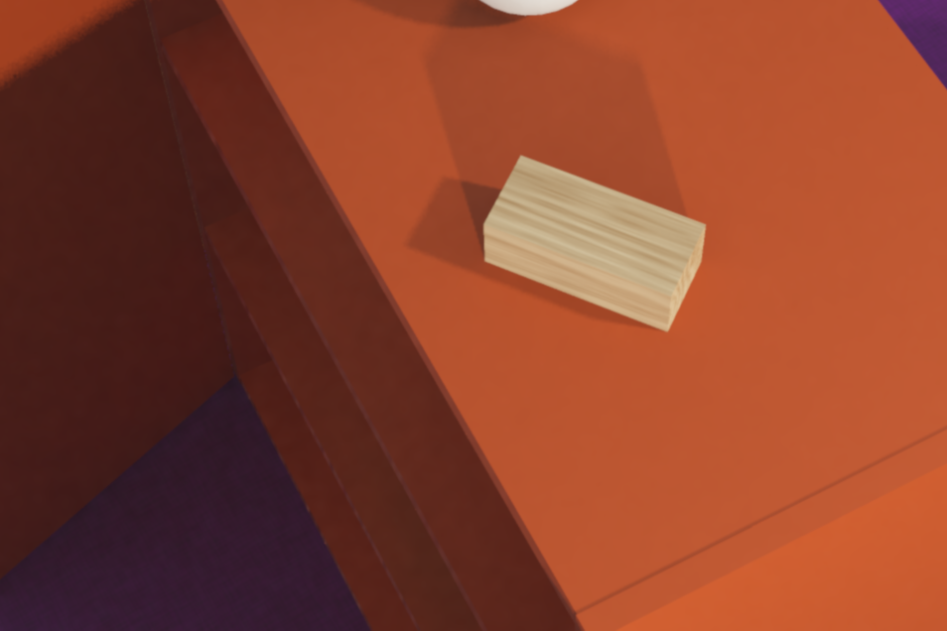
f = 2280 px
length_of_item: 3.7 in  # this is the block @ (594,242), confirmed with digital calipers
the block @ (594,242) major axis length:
3.7 in
